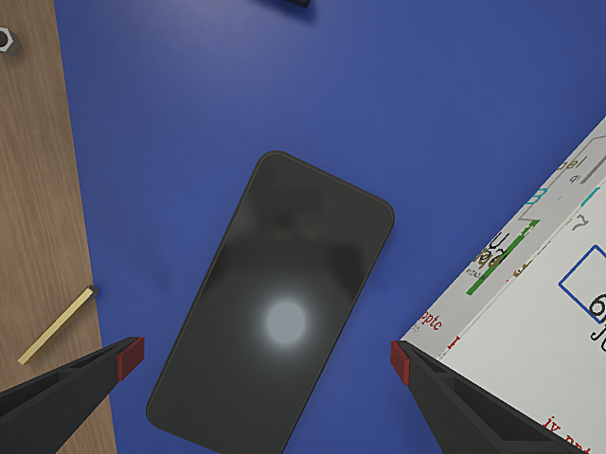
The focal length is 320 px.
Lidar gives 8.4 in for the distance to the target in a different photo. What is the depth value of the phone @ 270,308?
around 5.9 in
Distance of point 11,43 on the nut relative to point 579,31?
around 10.1 in
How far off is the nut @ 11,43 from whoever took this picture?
around 5.5 in
